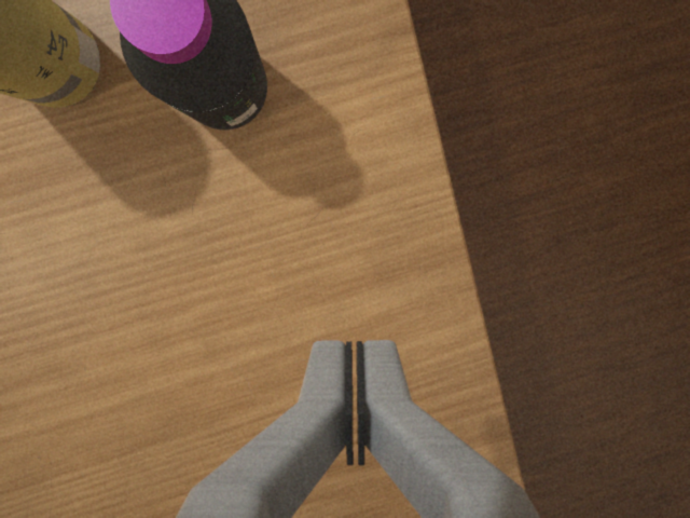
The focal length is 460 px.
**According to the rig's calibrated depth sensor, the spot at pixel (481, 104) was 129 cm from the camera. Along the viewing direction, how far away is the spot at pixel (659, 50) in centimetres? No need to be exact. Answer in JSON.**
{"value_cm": 131}

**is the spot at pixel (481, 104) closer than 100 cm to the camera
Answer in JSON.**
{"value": false}

